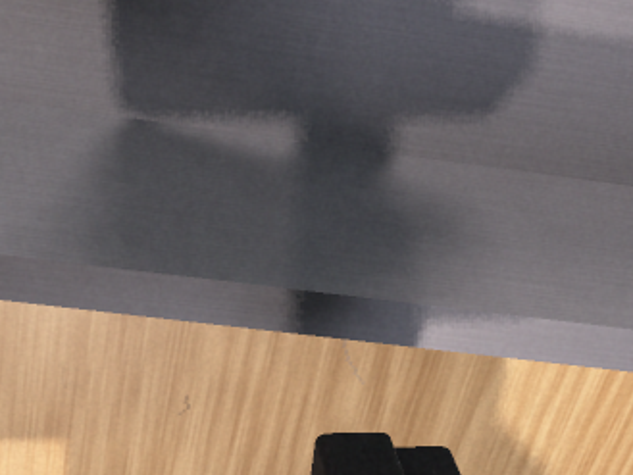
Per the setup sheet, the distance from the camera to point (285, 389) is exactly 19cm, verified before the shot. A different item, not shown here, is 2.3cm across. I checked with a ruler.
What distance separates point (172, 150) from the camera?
~14.6cm
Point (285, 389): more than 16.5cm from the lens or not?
yes
